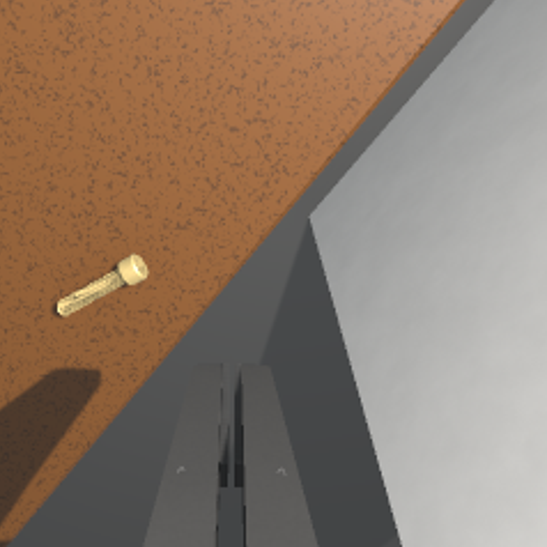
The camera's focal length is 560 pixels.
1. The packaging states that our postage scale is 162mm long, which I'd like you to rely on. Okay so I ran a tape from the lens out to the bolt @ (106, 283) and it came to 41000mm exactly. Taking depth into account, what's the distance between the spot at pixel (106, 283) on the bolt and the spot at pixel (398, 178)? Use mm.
About 792mm
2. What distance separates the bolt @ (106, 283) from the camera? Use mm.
It looks closer to 185mm, so I'd double-check that 41000mm.
